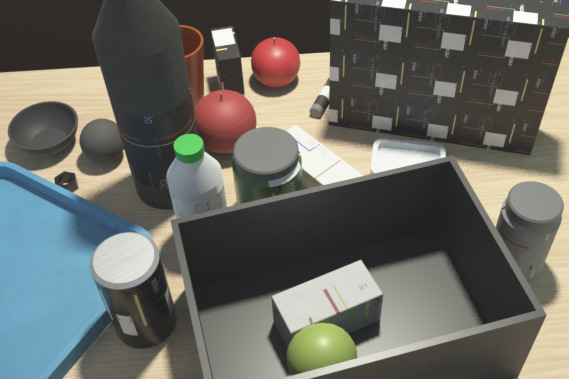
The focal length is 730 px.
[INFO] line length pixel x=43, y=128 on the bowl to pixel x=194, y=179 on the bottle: 33 centimeters
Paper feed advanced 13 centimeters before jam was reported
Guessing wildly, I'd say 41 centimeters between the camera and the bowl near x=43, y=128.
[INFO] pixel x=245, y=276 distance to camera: 81 centimeters
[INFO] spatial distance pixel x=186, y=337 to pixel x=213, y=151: 27 centimeters
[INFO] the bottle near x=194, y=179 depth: 75 centimeters
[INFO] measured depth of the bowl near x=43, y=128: 97 centimeters
